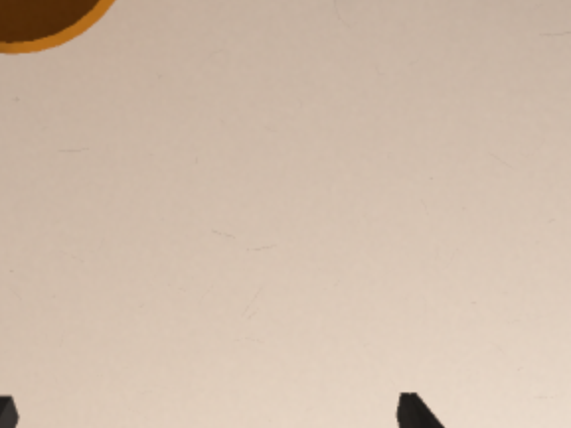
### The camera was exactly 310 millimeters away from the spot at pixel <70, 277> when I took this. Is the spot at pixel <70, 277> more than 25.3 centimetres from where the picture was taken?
Yep.

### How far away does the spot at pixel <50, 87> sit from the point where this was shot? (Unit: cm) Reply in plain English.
26.5 centimetres from the camera.

